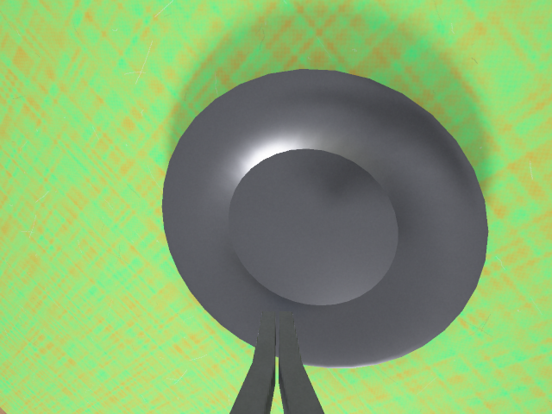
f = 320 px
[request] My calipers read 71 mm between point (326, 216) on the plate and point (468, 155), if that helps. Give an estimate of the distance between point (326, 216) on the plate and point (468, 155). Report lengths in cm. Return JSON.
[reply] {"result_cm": 7.1}
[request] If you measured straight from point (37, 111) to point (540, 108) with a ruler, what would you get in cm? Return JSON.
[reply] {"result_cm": 27}
